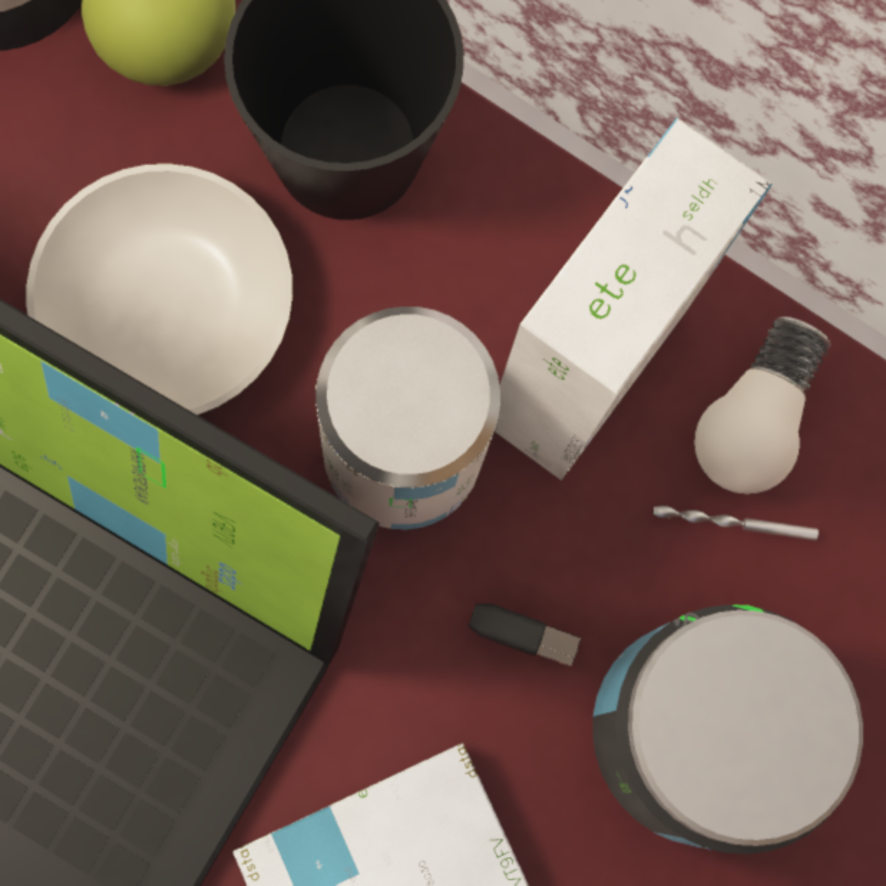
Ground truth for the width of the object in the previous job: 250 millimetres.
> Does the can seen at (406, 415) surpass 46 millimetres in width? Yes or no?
Yes
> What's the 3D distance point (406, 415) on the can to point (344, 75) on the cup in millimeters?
205 millimetres
